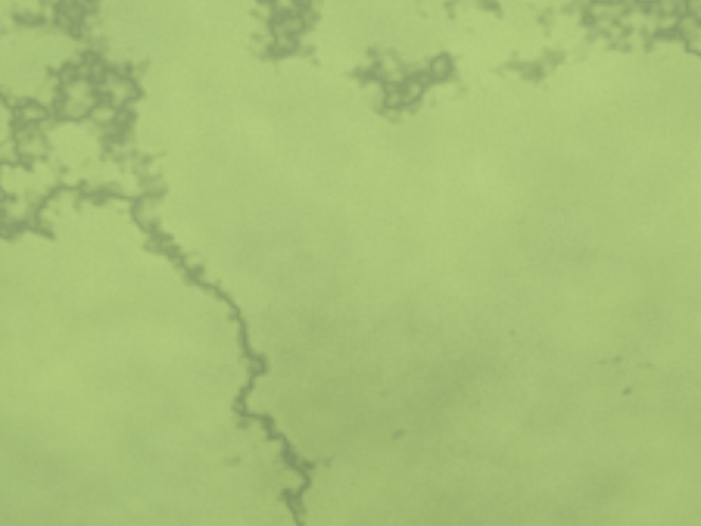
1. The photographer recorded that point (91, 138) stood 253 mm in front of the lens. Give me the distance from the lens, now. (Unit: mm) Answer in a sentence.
The camera is 253 mm from point (91, 138).
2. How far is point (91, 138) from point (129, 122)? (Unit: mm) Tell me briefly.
Straight line: 9 mm.
